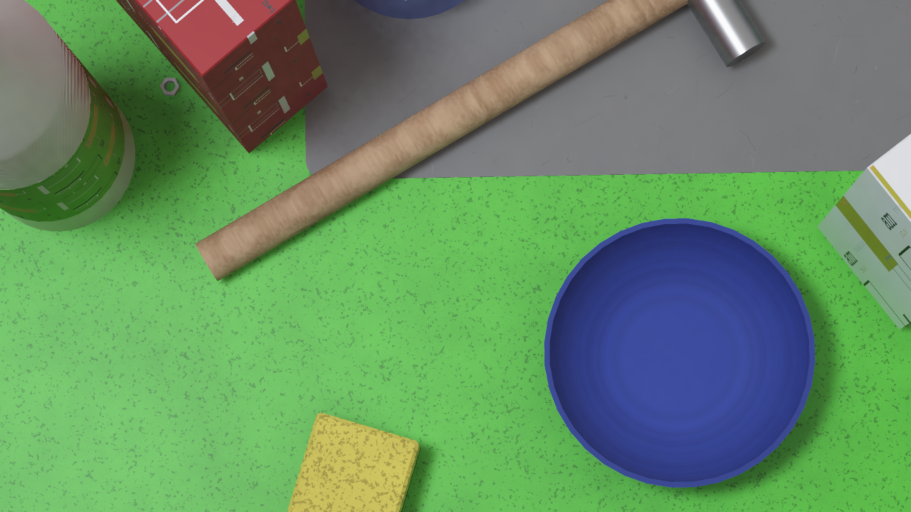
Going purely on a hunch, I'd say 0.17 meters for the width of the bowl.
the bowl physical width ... 0.15 meters.
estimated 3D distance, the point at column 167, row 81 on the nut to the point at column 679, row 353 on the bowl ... 0.33 meters.
